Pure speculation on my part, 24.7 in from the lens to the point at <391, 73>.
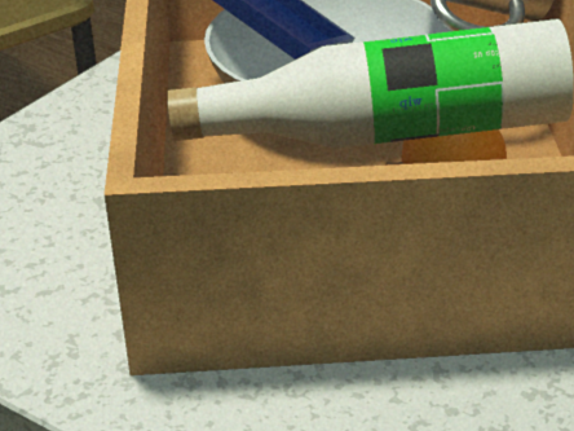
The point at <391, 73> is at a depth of 26.5 in.
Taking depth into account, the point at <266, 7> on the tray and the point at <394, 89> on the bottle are 9.1 in apart.
